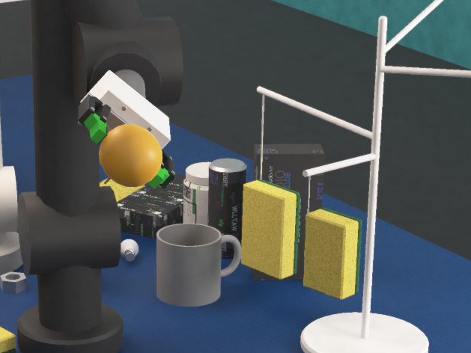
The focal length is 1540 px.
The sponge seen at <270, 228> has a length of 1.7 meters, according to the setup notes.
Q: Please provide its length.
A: That 1.7 meters doesn't fit this picture. I'd estimate 0.12 meters.
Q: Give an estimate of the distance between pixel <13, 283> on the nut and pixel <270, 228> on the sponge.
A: around 0.36 meters
